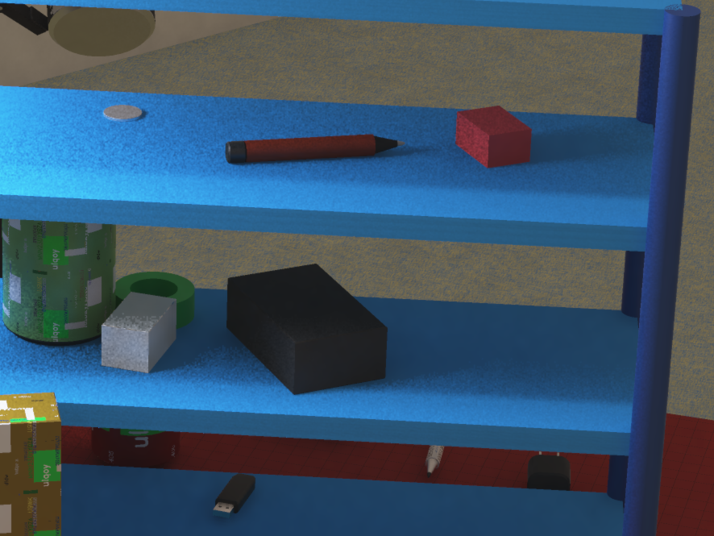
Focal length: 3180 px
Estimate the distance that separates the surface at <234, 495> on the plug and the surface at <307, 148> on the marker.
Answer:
Straight line: 29 centimetres.
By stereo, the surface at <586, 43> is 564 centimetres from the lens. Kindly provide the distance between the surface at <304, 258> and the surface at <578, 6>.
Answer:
It comes to 288 centimetres.
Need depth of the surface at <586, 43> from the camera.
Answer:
That's 564 centimetres.
